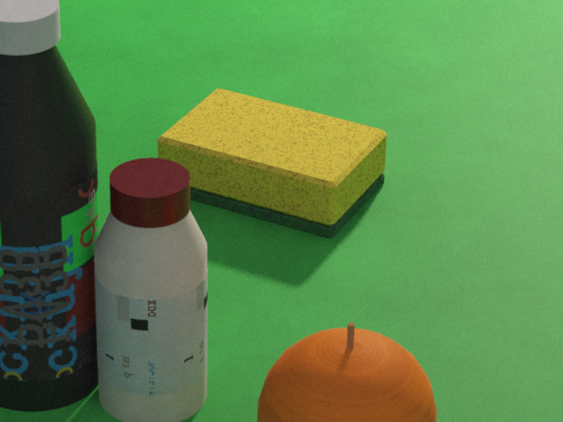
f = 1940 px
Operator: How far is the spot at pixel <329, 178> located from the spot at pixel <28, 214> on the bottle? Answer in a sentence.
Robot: The vector from the spot at pixel <28, 214> on the bottle to the spot at pixel <329, 178> has a length of 19 centimetres.
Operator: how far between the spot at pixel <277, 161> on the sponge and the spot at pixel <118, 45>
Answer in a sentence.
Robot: Taking depth into account, the spot at pixel <277, 161> on the sponge and the spot at pixel <118, 45> are 19.7 centimetres apart.
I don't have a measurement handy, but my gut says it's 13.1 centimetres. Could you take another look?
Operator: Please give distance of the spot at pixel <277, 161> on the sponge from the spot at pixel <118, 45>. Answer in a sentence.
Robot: The spot at pixel <277, 161> on the sponge and the spot at pixel <118, 45> are 19.7 centimetres apart.
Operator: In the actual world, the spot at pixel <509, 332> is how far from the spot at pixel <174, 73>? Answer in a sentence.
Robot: A straight line from the spot at pixel <509, 332> to the spot at pixel <174, 73> would be 27.9 centimetres long.
